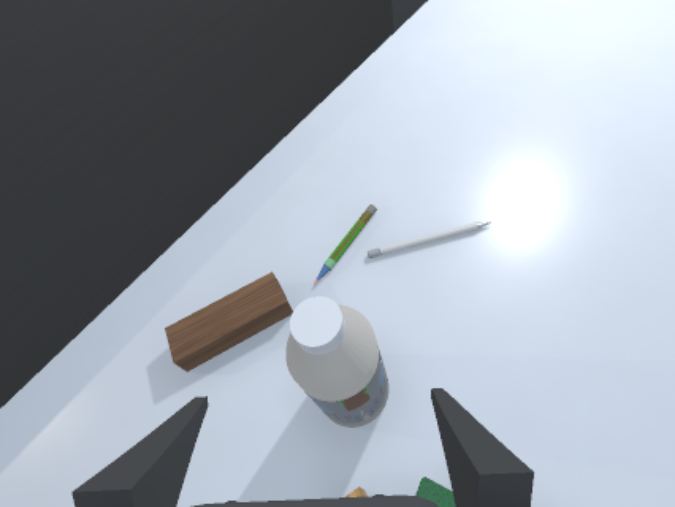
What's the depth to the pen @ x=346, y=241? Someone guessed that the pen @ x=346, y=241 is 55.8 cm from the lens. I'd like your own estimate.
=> 42.5 cm
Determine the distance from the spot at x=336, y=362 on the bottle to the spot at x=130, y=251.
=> 61.1 cm
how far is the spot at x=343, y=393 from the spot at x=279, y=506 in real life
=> 16.7 cm
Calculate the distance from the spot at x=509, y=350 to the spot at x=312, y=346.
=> 19.7 cm
